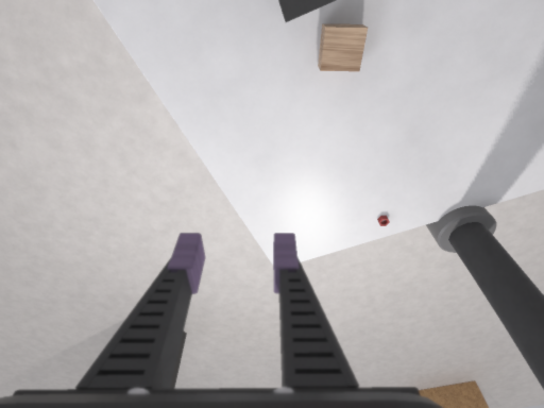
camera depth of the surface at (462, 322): 209.9 centimeters
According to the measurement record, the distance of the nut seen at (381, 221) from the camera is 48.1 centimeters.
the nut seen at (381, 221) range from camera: 48.1 centimeters
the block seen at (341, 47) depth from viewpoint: 30.2 centimeters
